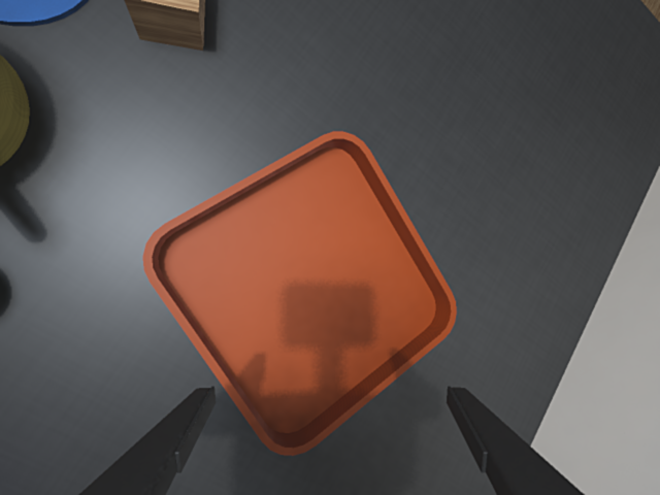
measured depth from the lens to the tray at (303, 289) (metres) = 0.24
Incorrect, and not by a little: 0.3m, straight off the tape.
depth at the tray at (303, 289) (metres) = 0.3
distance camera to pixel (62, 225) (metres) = 0.26
